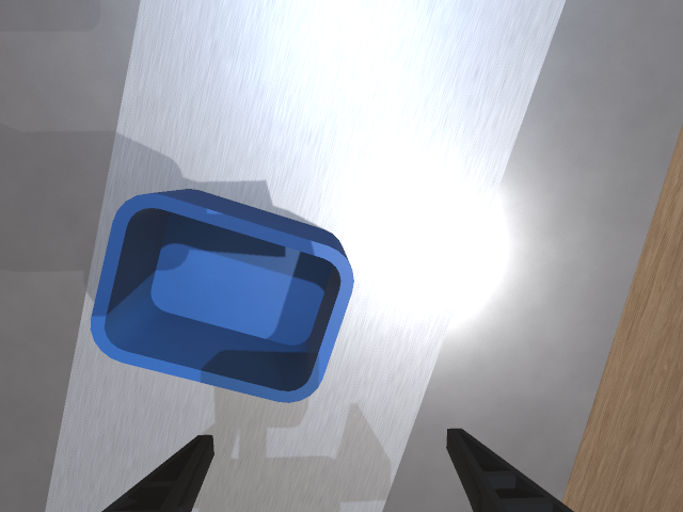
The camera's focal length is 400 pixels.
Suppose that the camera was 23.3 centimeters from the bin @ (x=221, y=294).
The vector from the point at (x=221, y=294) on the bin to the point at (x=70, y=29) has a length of 15.6 centimeters.
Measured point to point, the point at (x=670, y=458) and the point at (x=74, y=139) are 171.9 centimeters apart.
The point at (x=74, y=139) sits 21.4 centimeters from the camera.
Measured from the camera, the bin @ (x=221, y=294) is 23.3 centimeters away.
